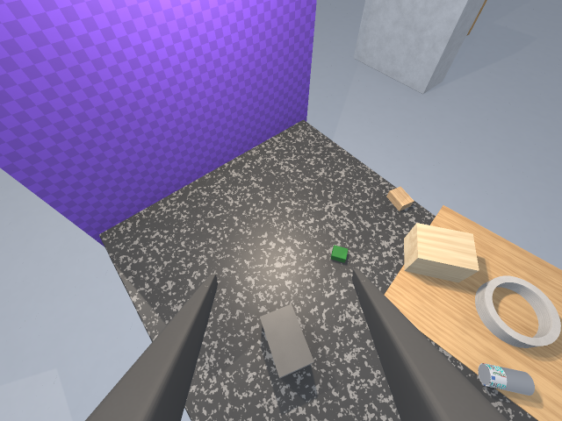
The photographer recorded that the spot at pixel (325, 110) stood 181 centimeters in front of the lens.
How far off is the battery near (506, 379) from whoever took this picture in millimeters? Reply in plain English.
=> Depth: 309 millimetres.
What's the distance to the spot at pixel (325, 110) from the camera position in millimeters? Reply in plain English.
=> It's 1810 millimetres, as stated.
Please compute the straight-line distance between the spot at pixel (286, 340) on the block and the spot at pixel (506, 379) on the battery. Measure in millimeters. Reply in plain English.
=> 260 millimetres
